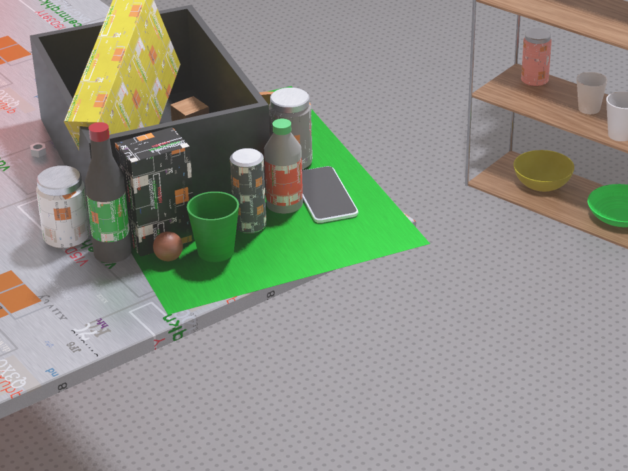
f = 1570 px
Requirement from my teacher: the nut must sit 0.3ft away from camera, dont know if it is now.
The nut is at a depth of 9ft.
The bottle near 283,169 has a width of 0.2ft.
